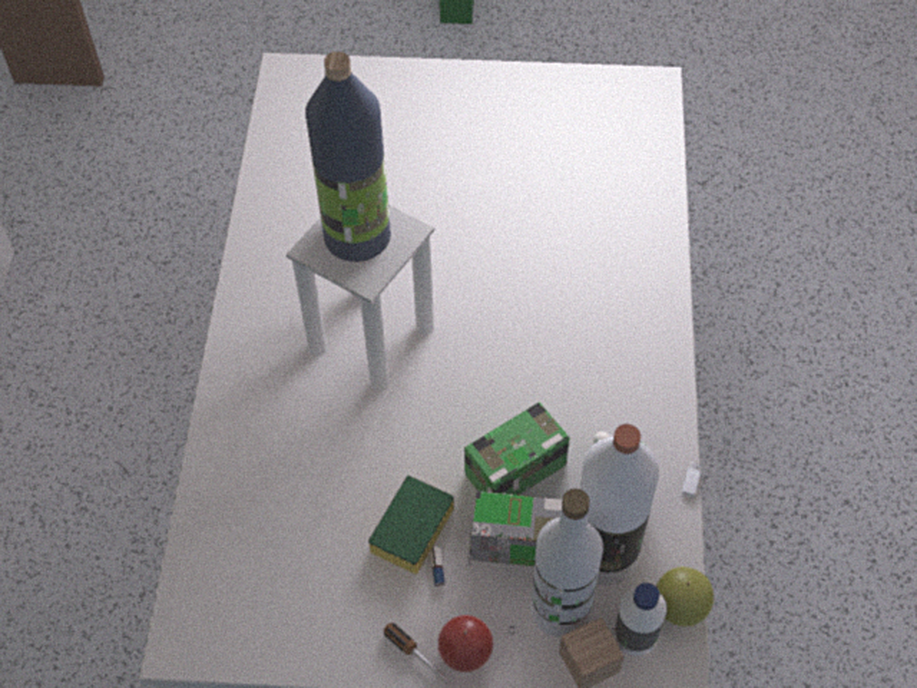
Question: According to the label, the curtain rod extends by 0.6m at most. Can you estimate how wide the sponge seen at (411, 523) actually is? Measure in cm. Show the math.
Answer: Depth ≈ 171.1 cm
Edges: (387, 510), (436, 538)
Size in pixels = √((436 - 387)² + (538 - 510)²) = 56 px
Focal length ≈ 1330 px
True size = depth · size in pixels / focal length = 171.1 · 56 / 1330 = 7.2 cm
